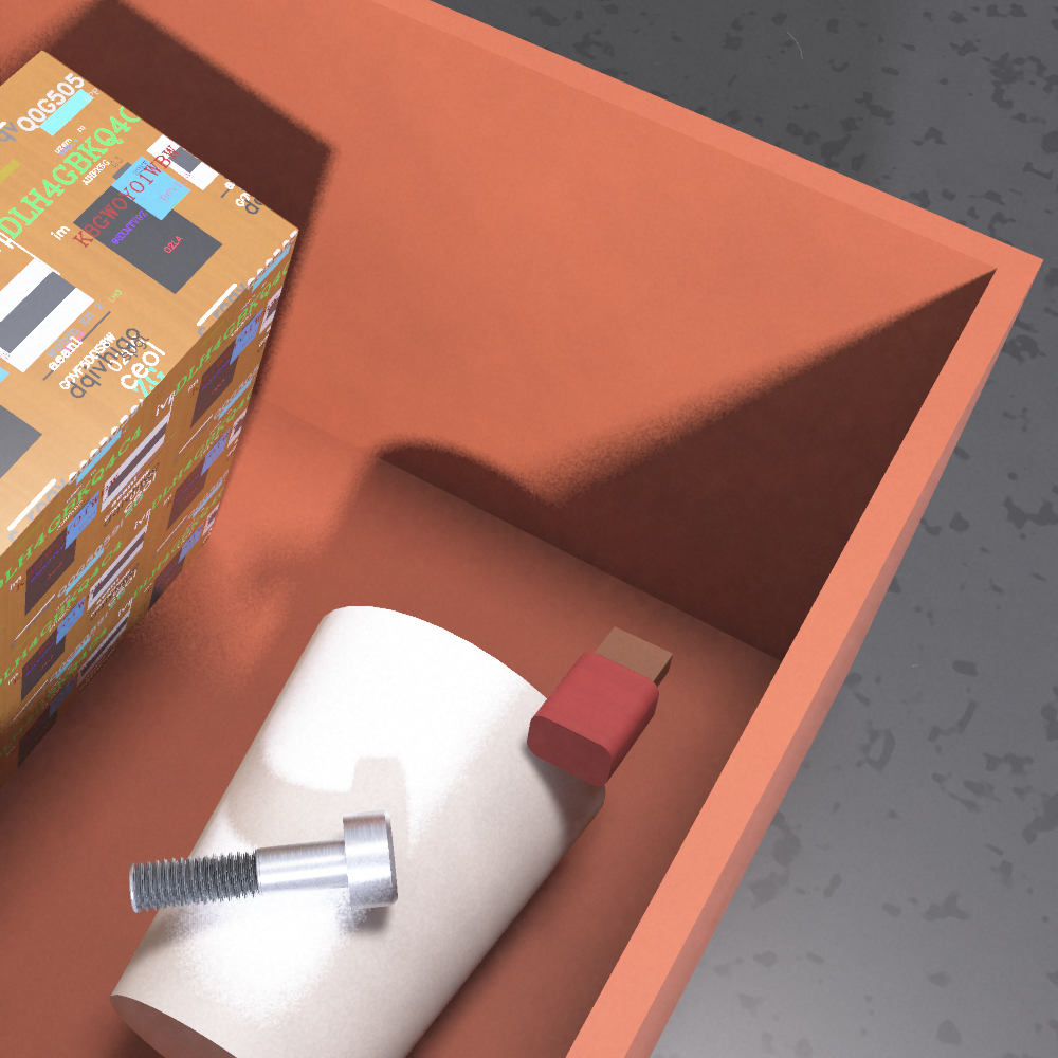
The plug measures 2 centimeters across.
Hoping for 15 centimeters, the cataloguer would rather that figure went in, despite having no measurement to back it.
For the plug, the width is 2 centimeters.
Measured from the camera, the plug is 34 centimeters away.
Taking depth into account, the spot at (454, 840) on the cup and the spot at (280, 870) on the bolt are 4 centimeters apart.
